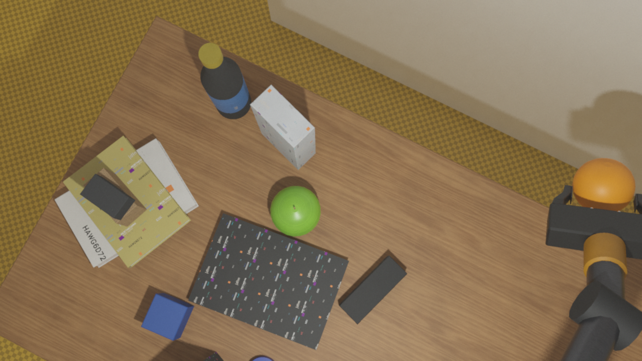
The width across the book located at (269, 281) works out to 14.6cm.
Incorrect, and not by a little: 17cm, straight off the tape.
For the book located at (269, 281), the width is 17cm.
